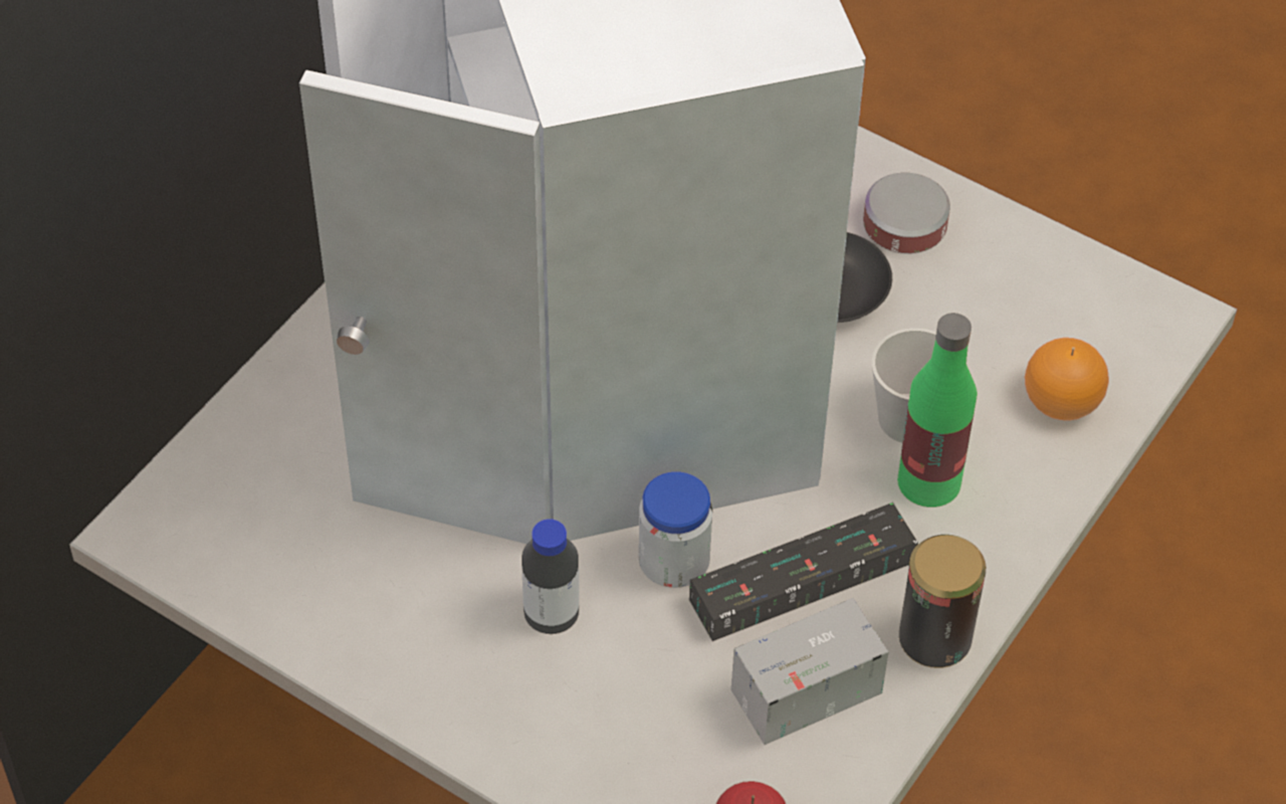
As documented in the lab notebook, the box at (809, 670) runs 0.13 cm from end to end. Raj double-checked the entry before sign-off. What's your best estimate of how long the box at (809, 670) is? 0.13 cm can't be right. It looks like about 0.13m.
